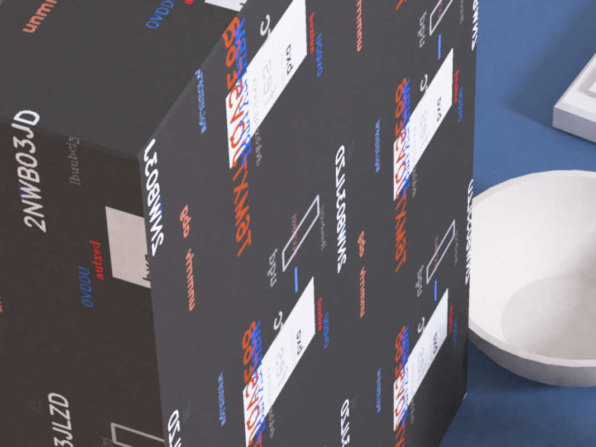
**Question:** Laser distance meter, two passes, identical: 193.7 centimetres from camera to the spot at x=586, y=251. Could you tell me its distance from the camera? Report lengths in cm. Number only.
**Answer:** 193.7

